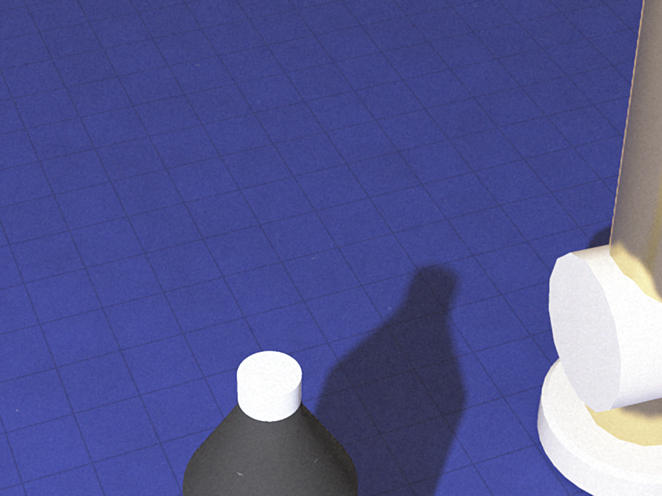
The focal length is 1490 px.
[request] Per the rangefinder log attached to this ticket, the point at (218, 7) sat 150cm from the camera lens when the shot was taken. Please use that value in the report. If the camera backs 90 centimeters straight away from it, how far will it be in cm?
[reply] 240
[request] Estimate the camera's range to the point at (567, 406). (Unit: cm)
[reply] 105.4
